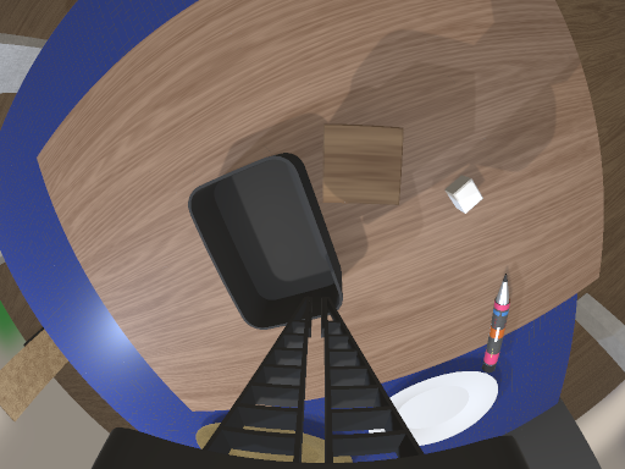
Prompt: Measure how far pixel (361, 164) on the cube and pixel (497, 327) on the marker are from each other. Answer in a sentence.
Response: It's about 228 millimetres.

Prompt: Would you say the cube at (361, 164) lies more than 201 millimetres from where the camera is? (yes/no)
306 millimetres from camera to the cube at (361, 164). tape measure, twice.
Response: yes

